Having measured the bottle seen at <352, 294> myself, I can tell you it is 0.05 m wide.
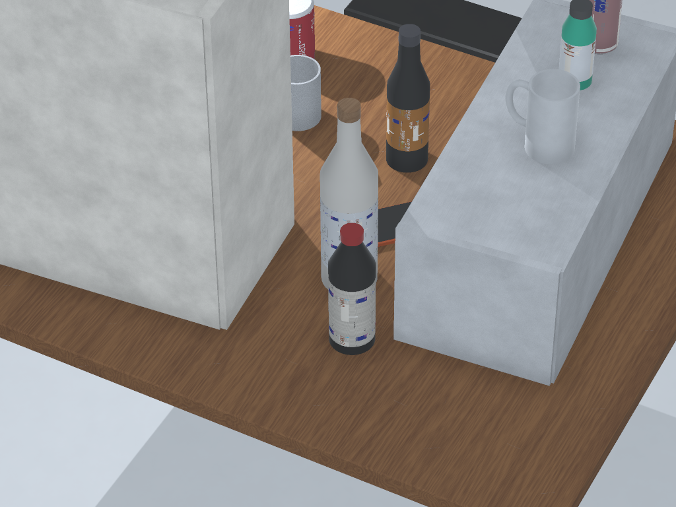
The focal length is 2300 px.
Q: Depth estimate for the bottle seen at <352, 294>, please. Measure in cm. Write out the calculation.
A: Real size = 5.0 cm (given)
Edge pixels: (328, 288), (375, 288)
Size in pixels = 375 - 328 = 47 px
Depth = focal length * real size / size in pixels = 2300 * 5.0 / 47 = 244.7 cm
